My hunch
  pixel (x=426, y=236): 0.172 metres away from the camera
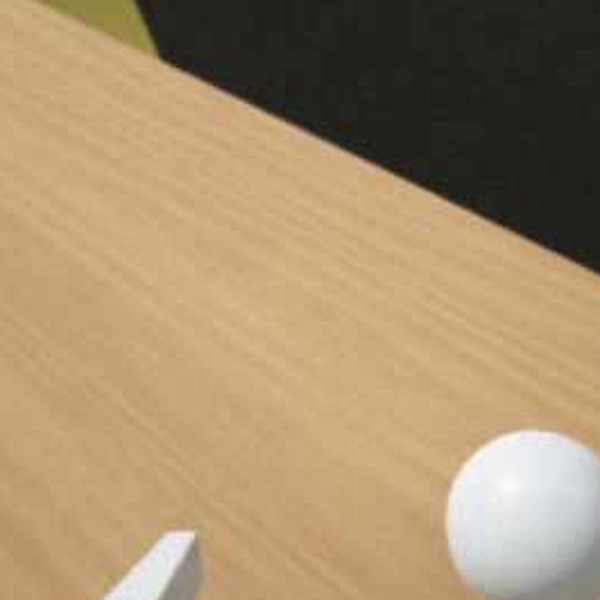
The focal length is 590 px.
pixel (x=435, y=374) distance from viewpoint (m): 0.167
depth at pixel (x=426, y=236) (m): 0.199
